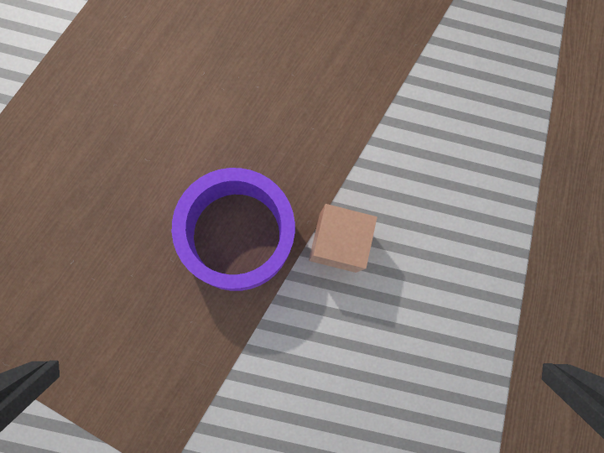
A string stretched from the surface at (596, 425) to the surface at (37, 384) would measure 4.3 inches.
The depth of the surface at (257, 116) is 18.2 inches.
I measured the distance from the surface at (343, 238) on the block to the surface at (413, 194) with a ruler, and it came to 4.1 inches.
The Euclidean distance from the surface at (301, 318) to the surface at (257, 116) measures 7.9 inches.
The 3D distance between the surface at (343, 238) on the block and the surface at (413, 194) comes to 4.1 inches.
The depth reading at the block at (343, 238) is 16.8 inches.
